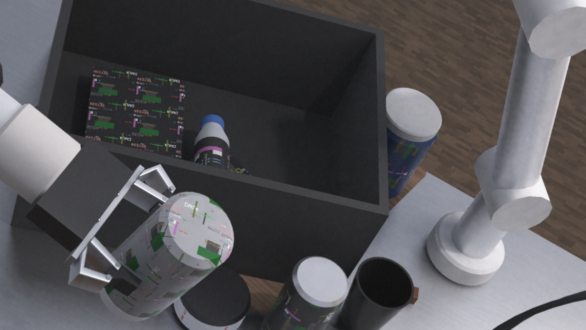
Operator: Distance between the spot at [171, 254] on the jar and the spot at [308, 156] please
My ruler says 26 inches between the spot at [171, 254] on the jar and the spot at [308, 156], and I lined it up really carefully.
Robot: 26 inches
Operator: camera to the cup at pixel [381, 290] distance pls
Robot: approximately 62 inches
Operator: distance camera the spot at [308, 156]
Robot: approximately 68.1 inches
